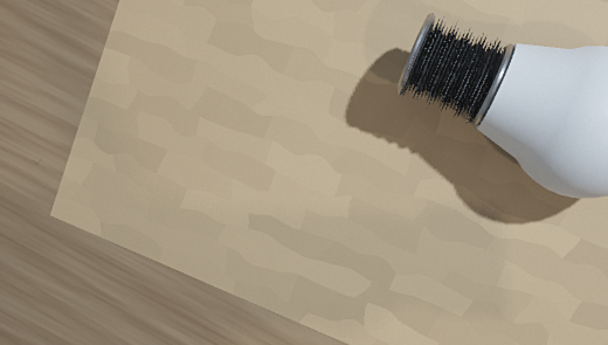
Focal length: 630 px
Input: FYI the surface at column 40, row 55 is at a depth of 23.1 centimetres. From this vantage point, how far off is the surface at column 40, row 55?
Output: 23.1 centimetres
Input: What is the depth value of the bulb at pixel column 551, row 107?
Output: 16.7 centimetres
